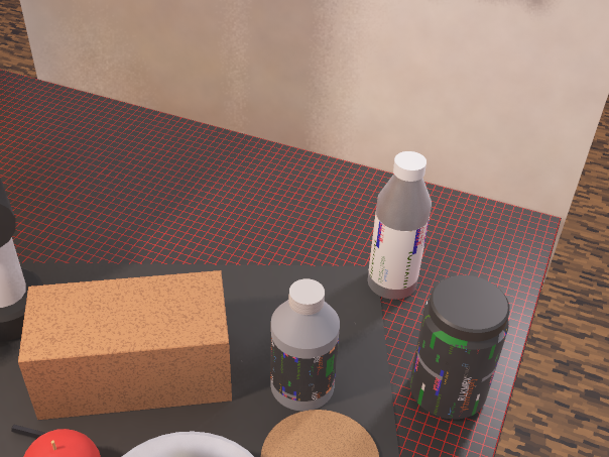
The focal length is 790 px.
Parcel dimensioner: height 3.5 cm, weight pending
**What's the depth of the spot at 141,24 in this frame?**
120.3 cm.

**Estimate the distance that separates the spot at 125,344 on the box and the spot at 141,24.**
67.2 cm.

